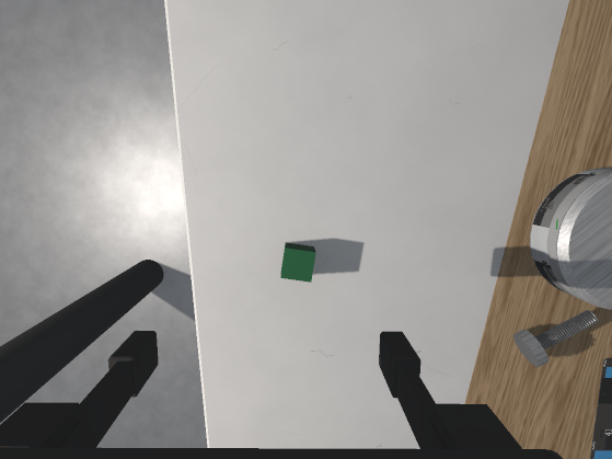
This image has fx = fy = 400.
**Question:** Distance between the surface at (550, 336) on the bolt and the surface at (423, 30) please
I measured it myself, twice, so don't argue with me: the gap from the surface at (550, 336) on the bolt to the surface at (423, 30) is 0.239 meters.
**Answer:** 0.239 meters

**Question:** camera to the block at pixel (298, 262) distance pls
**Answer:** approx. 0.277 meters

